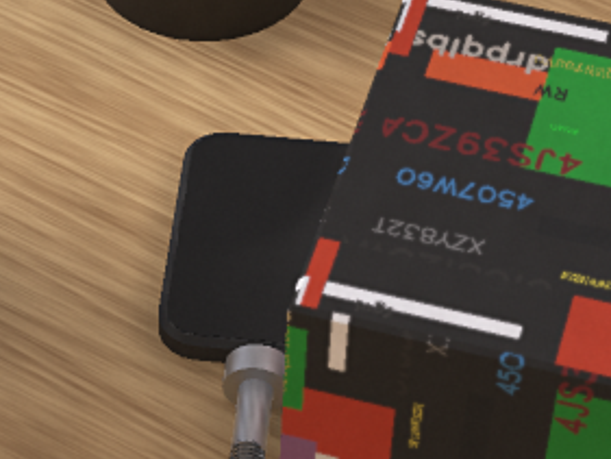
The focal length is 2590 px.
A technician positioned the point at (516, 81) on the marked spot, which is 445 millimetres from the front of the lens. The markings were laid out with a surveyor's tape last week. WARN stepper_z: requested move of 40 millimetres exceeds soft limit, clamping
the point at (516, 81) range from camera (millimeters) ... 445
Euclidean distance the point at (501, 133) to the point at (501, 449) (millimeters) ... 54
